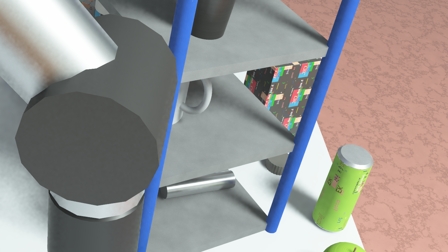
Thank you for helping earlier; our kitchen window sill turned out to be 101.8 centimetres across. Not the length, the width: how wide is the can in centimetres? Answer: 5.2
